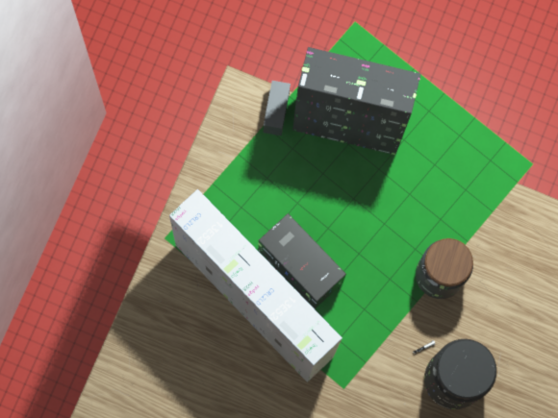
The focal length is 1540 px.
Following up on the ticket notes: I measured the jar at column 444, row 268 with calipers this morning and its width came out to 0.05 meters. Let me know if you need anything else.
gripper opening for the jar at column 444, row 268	0.05 meters
